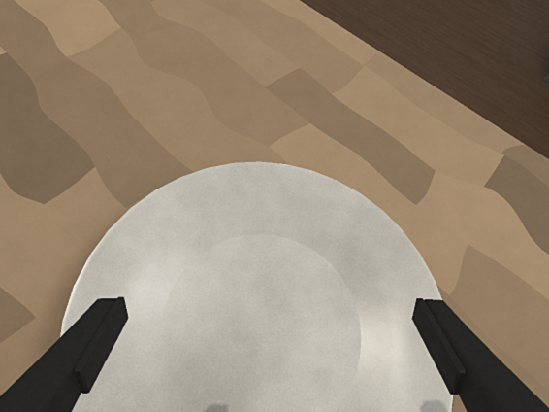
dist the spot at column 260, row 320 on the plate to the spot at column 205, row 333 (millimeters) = 31
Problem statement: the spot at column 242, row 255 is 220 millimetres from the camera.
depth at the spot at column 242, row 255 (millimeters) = 220
